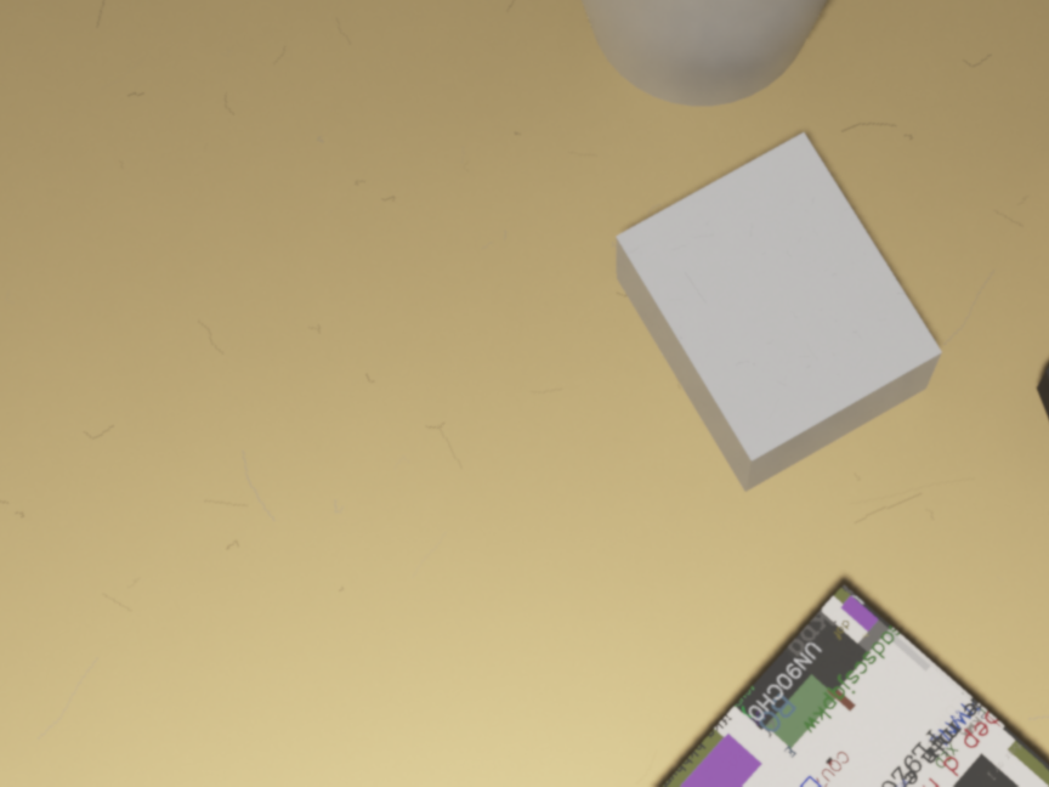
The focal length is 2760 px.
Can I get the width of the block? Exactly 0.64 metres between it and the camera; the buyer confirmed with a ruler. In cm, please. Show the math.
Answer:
Depth = 64.0 cm (given)
Opposite edges: (672, 371), (875, 249)
Apparent size = sqrt((875 - 672)^2 + (371 - 249)^2) = 237 px
True size = depth * apparent size / focal length = 64.0 * 237 / 2760 = 5.5 cm
